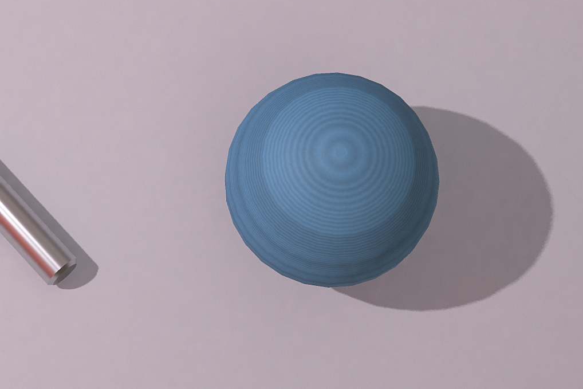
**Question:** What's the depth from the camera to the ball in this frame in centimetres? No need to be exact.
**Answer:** 43

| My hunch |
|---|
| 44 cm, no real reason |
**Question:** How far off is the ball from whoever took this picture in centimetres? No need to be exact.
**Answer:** 43

